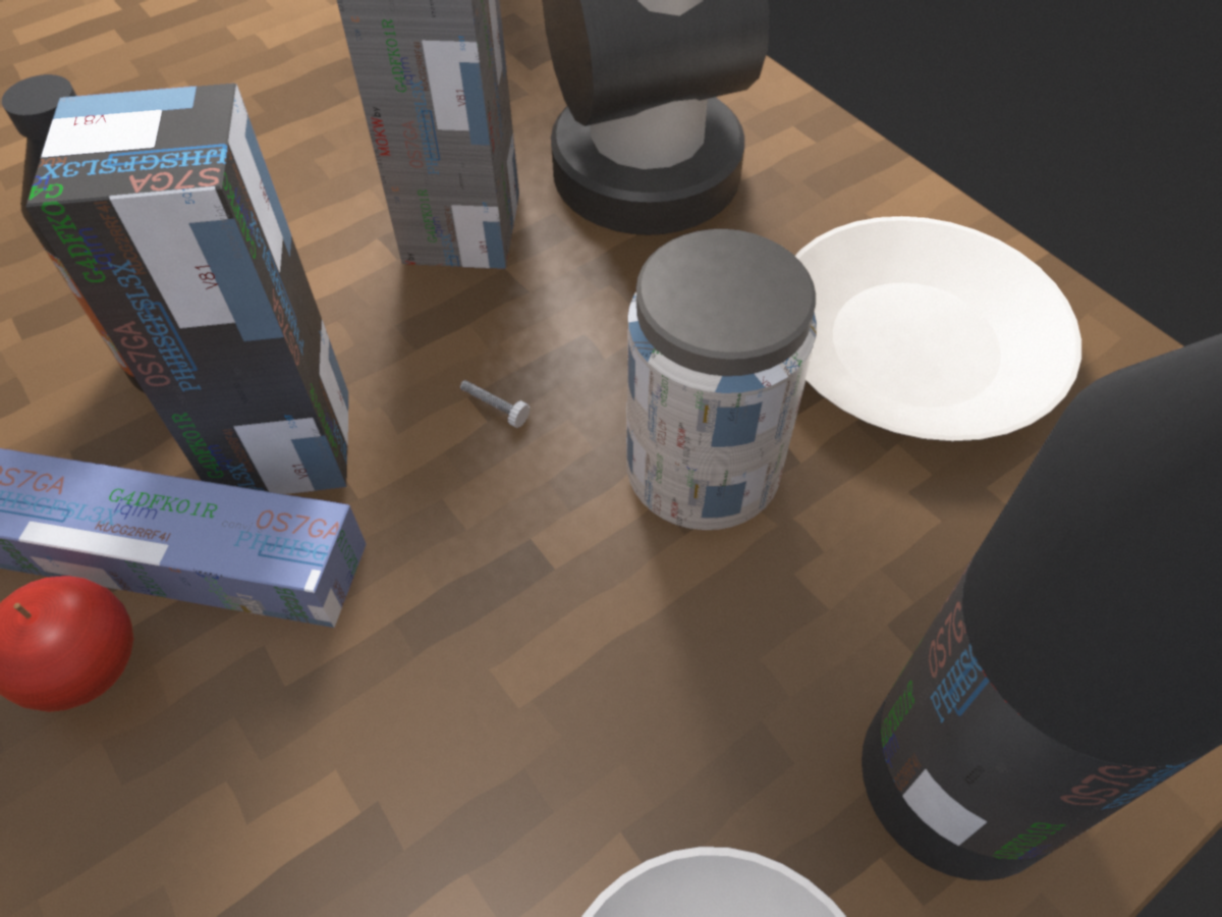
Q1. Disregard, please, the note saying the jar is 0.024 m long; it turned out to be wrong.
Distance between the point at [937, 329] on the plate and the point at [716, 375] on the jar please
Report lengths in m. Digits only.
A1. 0.237

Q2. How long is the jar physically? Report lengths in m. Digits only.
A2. 0.152

